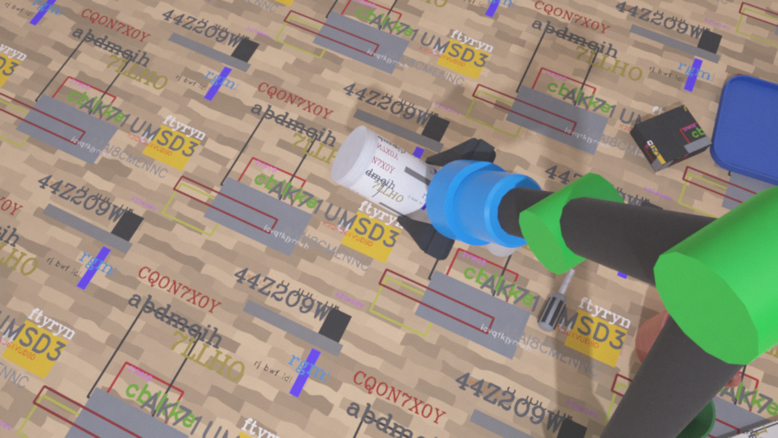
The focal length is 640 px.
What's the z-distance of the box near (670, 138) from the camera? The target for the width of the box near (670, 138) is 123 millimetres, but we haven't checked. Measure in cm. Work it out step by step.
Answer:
True size ≈ 9.4 cm
Endpoints: (640, 150), (699, 125)
Size in pixels = √((699 - 640)² + (150 - 125)²) = 64 px
Depth = focal length · true size / size in pixels = 640 · 9.4 / 64 = 94.0 cm
